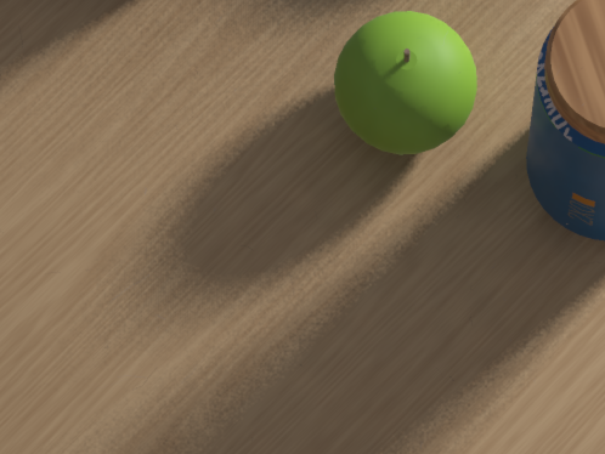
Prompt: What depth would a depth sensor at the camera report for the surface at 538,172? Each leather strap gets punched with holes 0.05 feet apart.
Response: 7 feet

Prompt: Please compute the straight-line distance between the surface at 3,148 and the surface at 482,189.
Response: 0.7 feet

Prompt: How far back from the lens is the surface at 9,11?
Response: 7.2 feet

